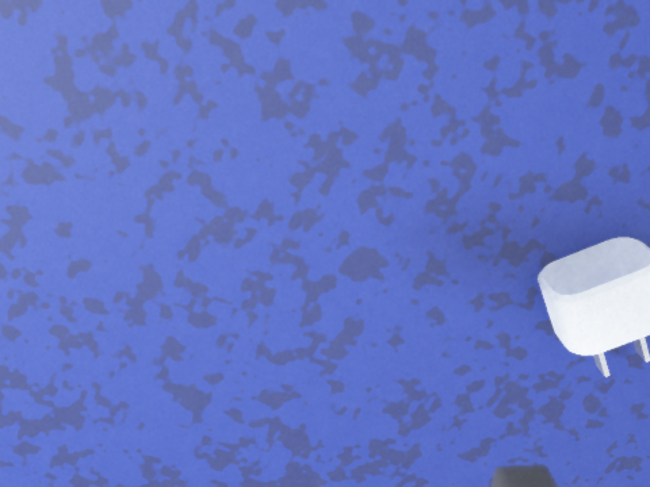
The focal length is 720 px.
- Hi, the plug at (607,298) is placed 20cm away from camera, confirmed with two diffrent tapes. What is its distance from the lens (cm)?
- 20cm.
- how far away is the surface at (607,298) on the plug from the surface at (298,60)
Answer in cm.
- About 10.6cm.
